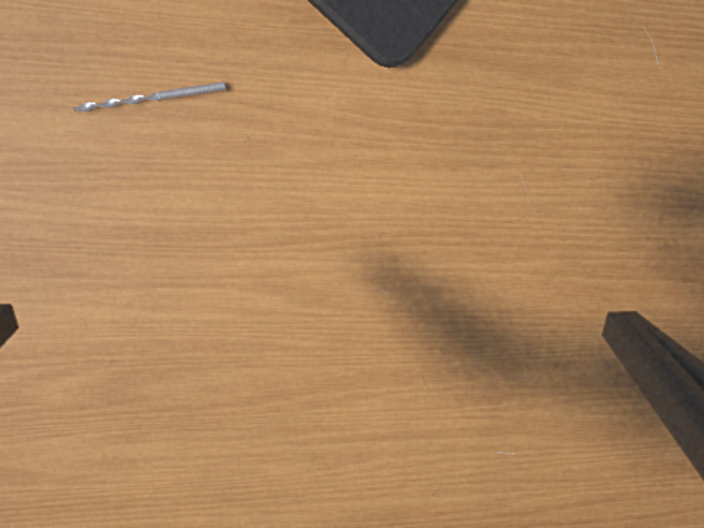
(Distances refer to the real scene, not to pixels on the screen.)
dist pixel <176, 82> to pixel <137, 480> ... 15.5 cm.
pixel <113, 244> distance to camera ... 20.9 cm.
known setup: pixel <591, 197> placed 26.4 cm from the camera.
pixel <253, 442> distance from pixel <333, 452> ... 3.8 cm.
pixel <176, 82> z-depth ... 22.5 cm.
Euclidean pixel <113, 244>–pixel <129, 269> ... 1.2 cm.
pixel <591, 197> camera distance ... 26.4 cm.
